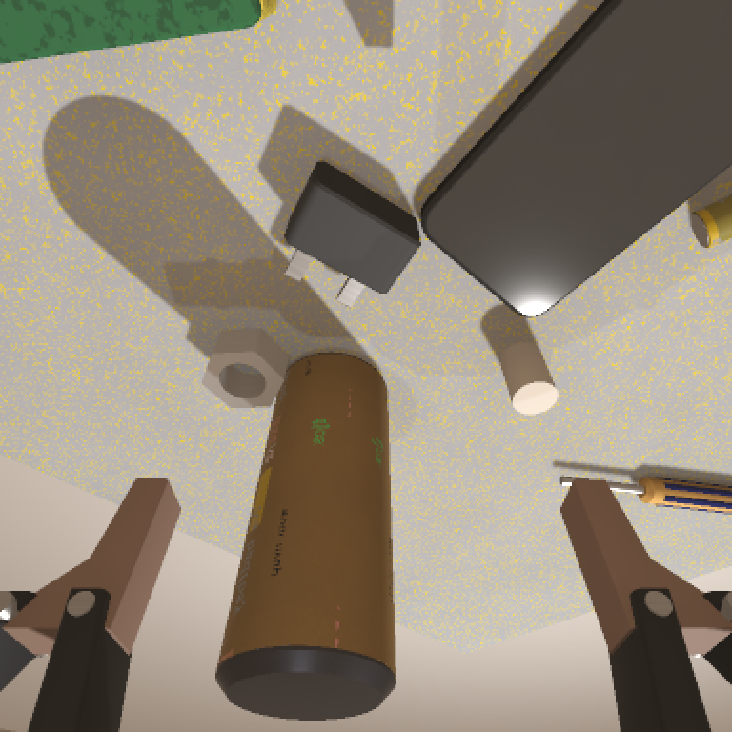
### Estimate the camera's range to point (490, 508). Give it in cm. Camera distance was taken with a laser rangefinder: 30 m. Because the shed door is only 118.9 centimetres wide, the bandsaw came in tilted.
Roughly 30 centimetres. The 30 m figure must have the wrong number or unit.

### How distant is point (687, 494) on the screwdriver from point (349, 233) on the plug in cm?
24.7 centimetres

